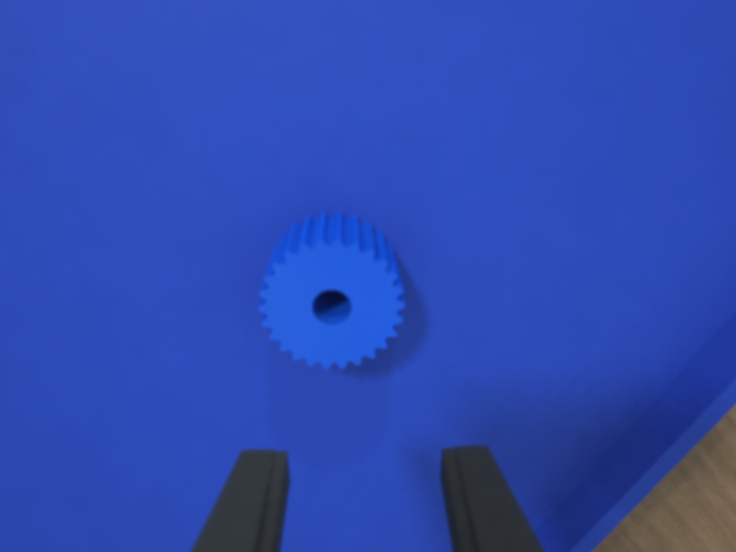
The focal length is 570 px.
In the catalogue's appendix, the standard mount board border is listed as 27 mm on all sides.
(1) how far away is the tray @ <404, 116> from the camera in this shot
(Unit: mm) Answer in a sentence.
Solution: It's 120 mm away.
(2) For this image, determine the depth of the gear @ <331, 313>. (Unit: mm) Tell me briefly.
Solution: Estimated at 124 mm.
